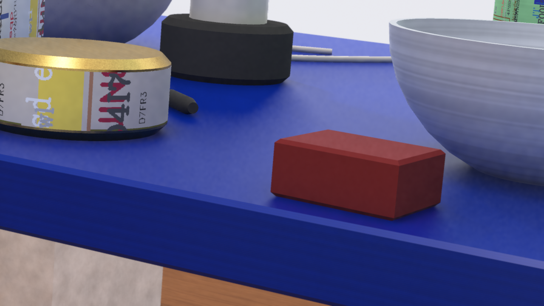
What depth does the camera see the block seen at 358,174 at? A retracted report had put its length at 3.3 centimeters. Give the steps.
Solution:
Actual span ≈ 6.2 cm
Edge pixels: (273, 159), (441, 189)
Span in the image = √((441 − 273)² + (189 − 159)²) = 171 px
Focal length ≈ 1280 px
Distance = focal length × actual span / span in the image = 1280 × 6.2 / 171 = 46.4 cm
